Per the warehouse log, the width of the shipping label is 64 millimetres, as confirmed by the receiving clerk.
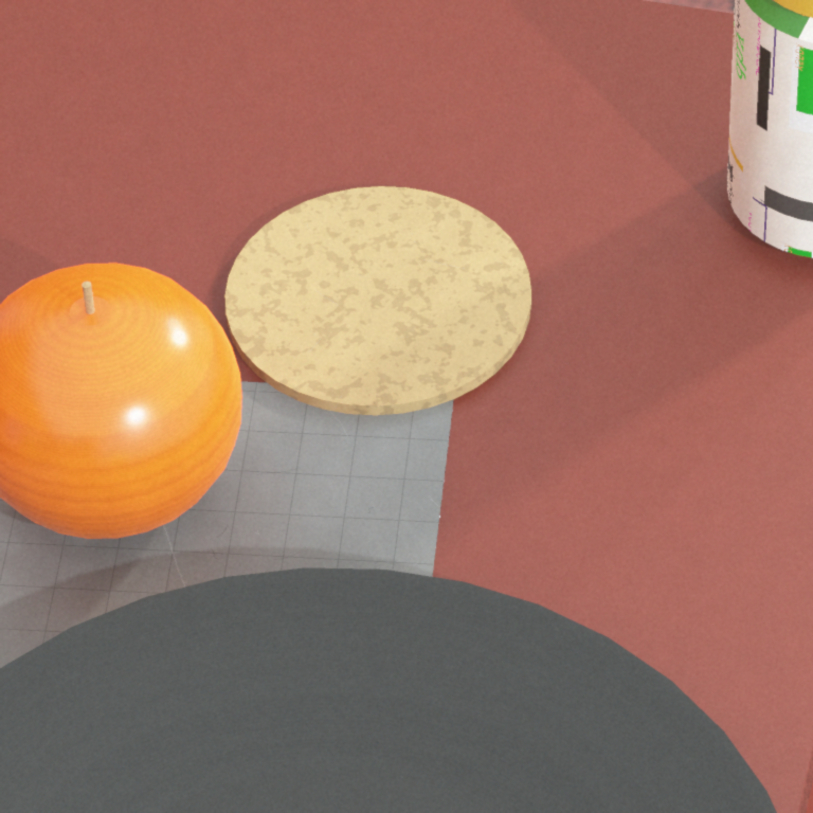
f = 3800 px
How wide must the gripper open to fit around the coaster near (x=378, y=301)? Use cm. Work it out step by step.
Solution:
Depth: about 112.2 cm
Edges: (226, 300), (530, 300)
Apparent span = 530 - 226 = 304 px
Physical span = depth * apparent span / focal length = 112.2 * 304 / 3800 = 9.0 cm
